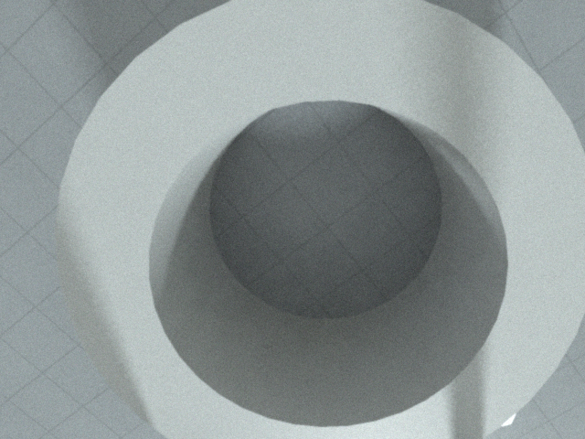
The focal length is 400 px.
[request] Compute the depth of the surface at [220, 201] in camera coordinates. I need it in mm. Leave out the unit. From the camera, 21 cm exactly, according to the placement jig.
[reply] 210
